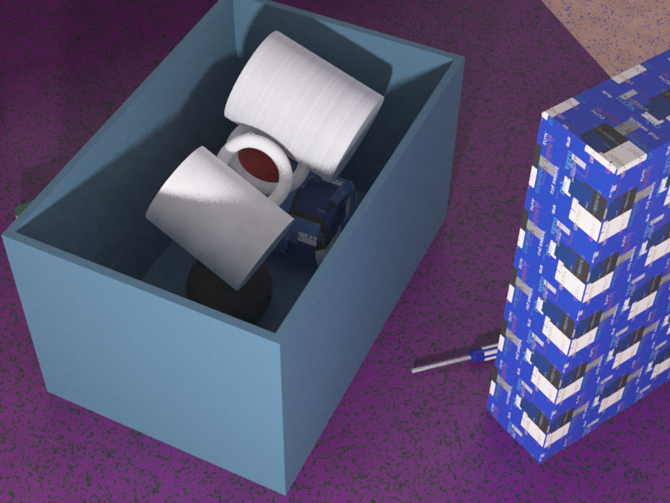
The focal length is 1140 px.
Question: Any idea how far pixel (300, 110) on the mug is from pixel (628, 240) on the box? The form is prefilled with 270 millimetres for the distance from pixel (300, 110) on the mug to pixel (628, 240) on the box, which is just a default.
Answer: 267 millimetres

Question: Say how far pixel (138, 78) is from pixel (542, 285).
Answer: 537 millimetres

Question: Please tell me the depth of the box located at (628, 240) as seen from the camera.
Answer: 664 millimetres

